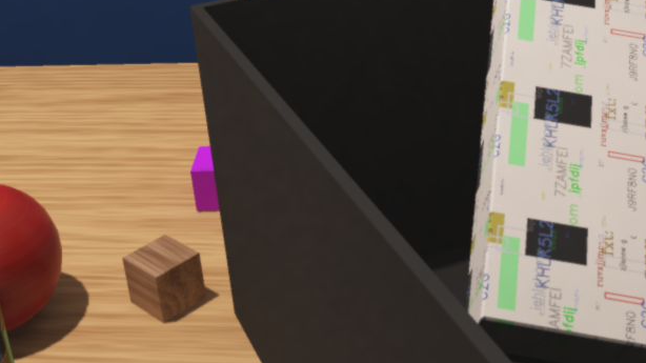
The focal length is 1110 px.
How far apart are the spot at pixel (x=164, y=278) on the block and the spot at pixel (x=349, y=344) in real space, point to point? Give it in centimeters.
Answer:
Approximately 20.4 cm
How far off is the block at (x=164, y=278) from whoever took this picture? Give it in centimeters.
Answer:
Approximately 56.7 cm
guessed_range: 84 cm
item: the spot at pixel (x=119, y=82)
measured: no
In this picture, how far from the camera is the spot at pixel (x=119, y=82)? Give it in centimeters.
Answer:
Approximately 84.2 cm
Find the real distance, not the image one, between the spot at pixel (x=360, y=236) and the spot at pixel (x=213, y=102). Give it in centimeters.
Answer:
Approximately 17.6 cm
